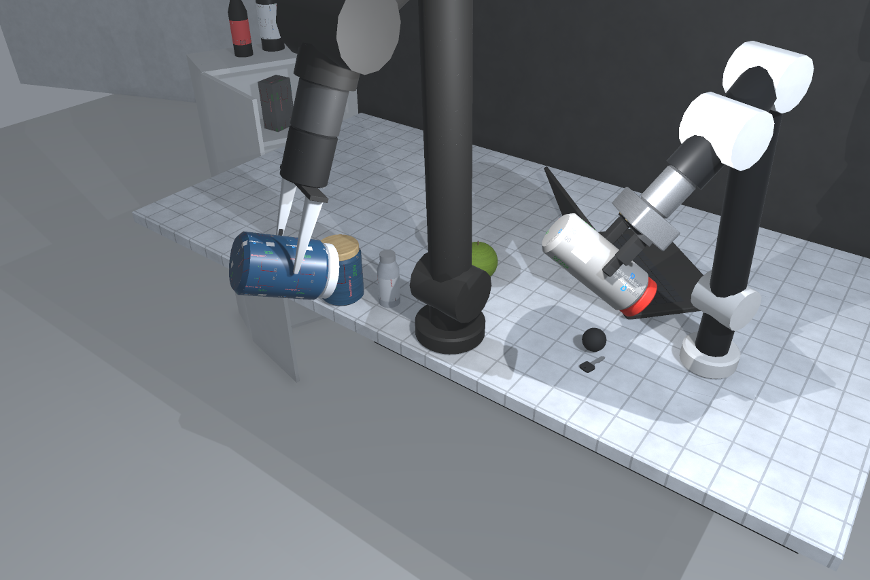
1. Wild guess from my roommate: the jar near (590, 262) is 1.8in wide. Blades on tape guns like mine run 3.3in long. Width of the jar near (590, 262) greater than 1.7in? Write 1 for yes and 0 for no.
1
